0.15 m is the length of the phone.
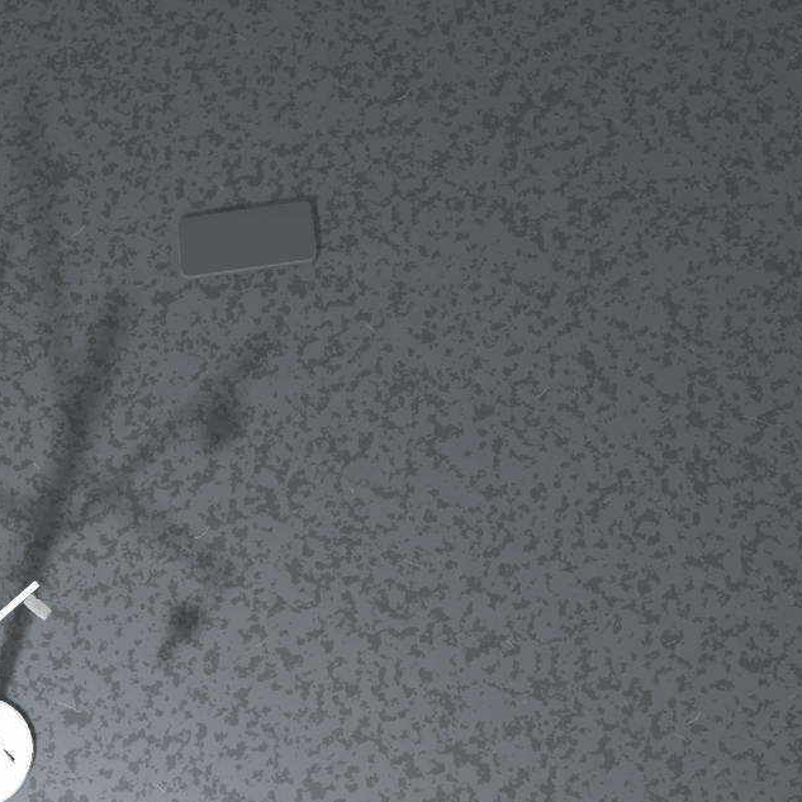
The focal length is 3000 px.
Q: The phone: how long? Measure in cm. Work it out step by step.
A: True size: about 15.0 cm (your figure)
Answer: 15.0 cm
